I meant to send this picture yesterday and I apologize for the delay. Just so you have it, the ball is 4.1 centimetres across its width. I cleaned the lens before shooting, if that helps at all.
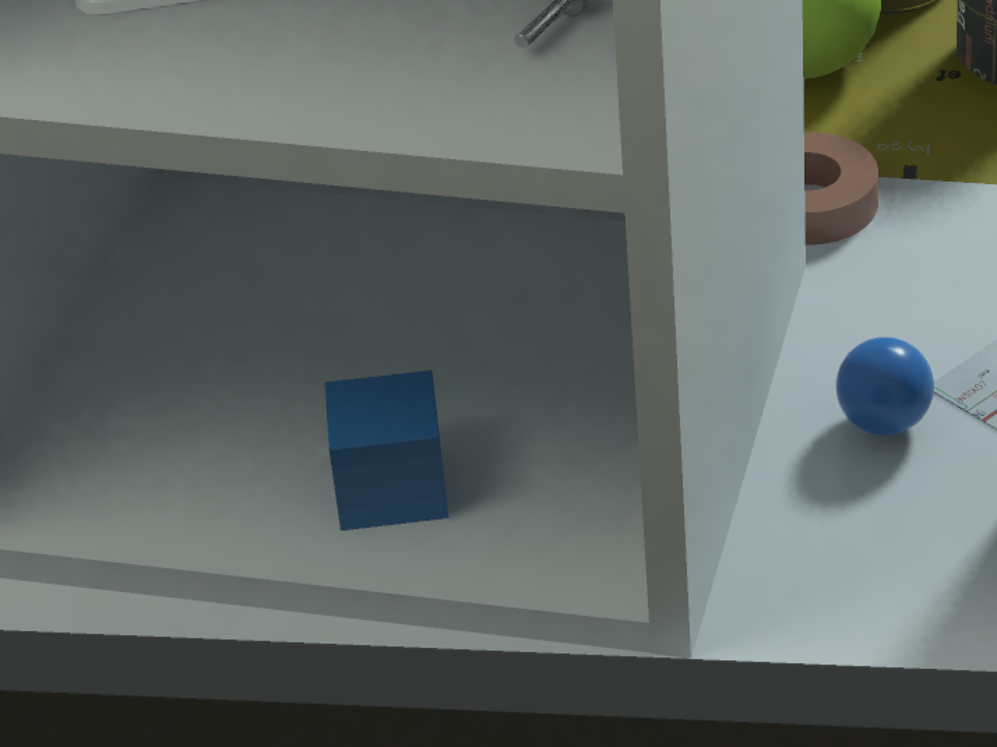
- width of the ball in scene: 4.1 centimetres.
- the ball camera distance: 125.2 centimetres.
